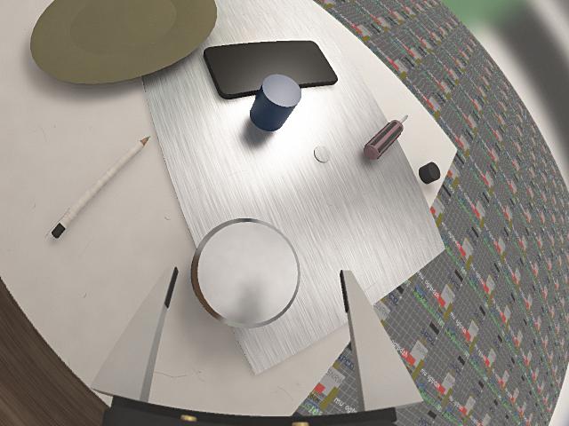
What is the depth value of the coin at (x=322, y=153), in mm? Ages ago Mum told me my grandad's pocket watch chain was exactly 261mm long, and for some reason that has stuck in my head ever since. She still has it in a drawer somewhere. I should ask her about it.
Somewhere near 298mm.
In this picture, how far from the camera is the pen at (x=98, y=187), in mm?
About 207mm.
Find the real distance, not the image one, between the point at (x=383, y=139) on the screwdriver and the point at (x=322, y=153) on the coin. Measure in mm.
Approximately 80mm.
